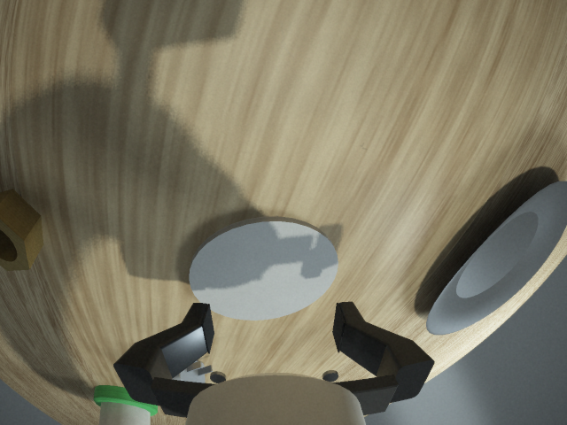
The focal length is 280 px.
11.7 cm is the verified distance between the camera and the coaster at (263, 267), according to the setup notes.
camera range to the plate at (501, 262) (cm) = 17.2
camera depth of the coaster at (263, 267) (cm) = 11.7
